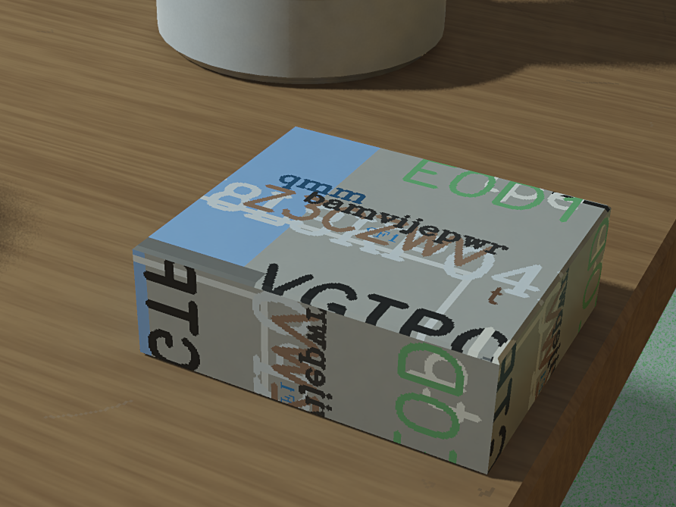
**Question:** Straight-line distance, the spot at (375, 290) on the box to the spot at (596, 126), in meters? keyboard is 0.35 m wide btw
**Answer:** ~0.163 m

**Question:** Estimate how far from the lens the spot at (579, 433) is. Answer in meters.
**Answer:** ~0.278 m

